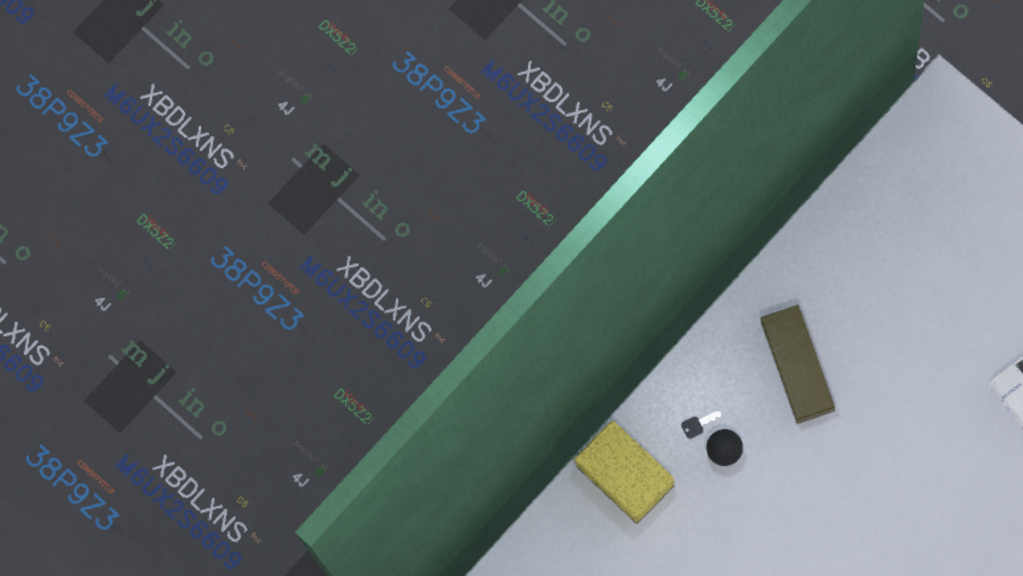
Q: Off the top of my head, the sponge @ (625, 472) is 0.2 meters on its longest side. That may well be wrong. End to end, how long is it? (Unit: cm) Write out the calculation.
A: Distance ≈ 396.0 cm
Opposite edges: (591, 440), (657, 502)
Apparent size = √((657 − 591)² + (502 − 440)²) = 91 px
Focal length ≈ 3720 px
True size = distance × apparent size ÷ focal length = 396.0 × 91 ÷ 3720 = 9.7 cm
